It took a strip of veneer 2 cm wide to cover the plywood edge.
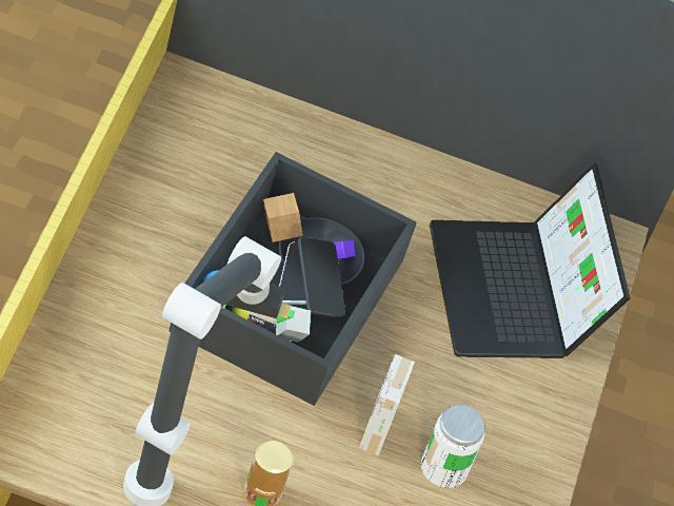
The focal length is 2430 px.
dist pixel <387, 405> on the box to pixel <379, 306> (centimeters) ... 37
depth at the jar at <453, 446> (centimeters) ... 423
